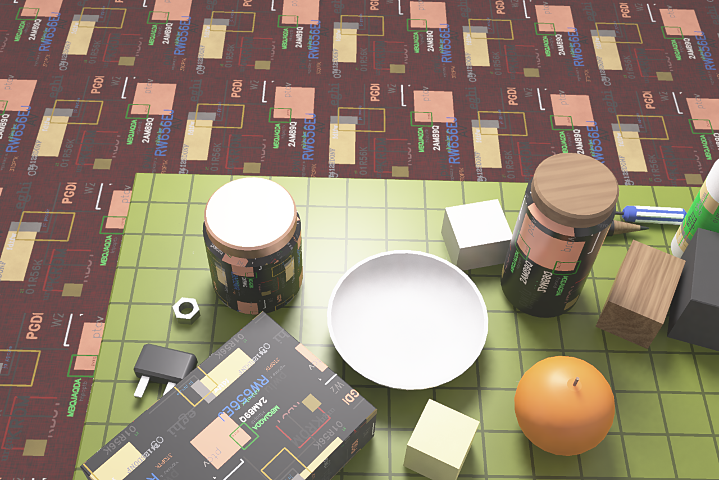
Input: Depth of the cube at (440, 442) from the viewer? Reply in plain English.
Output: Along the camera's viewing axis, the cube at (440, 442) is 629 mm out.
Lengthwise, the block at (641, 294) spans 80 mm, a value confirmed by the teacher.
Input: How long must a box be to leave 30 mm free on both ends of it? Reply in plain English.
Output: That comes to 140 mm.
